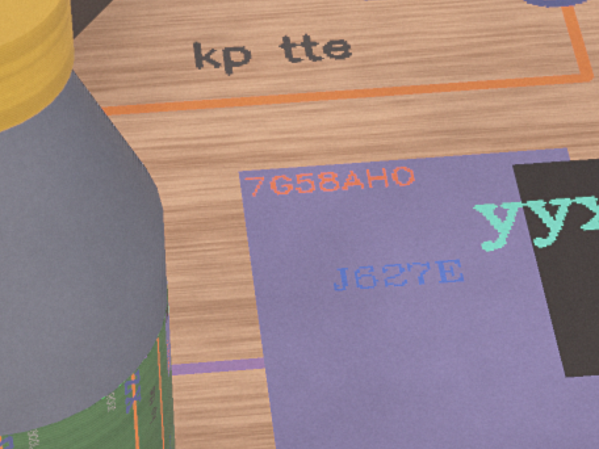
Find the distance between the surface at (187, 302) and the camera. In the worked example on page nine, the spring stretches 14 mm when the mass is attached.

448 mm.

